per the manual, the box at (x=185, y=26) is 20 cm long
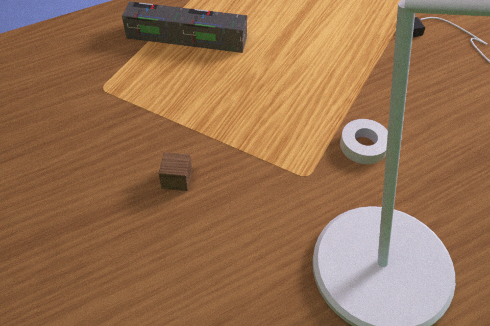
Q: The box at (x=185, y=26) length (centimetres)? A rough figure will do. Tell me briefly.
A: 20 cm end to end.
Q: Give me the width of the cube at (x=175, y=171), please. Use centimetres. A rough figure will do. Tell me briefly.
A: 4 cm
